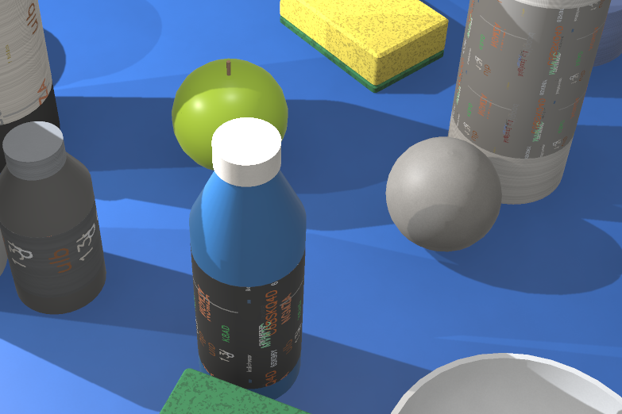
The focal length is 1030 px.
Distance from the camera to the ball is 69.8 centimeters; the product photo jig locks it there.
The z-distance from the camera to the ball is 69.8 centimeters.
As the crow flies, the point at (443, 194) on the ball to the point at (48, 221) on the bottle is 26.2 centimeters.
